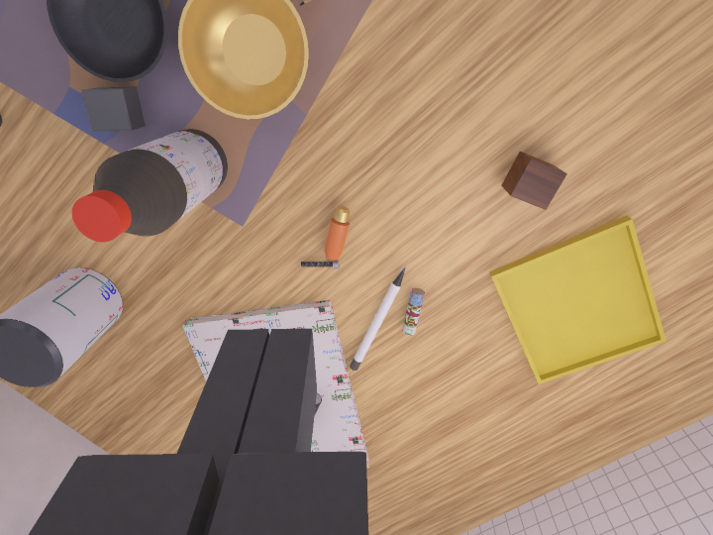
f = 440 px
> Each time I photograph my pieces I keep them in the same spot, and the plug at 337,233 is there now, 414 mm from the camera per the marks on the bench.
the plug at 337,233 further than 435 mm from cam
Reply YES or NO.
NO
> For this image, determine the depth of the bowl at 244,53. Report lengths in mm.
365 mm
